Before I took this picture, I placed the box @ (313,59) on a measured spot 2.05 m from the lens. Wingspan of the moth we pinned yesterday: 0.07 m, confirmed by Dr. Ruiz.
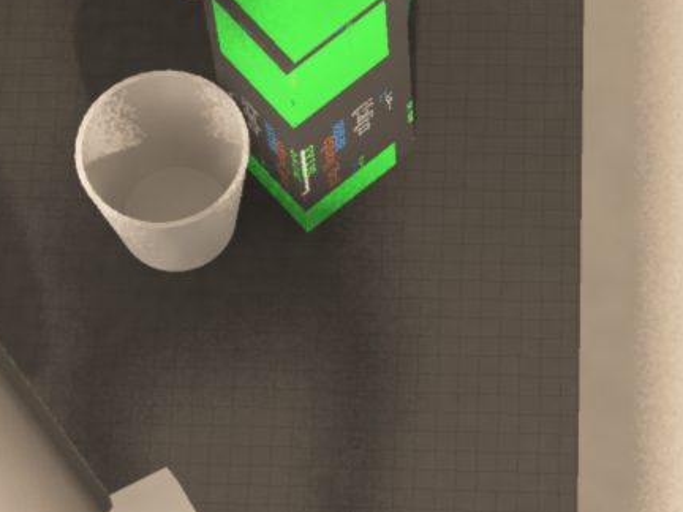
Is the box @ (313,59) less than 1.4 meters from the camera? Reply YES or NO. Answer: NO
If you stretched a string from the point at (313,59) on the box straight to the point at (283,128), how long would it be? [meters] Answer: 0.1
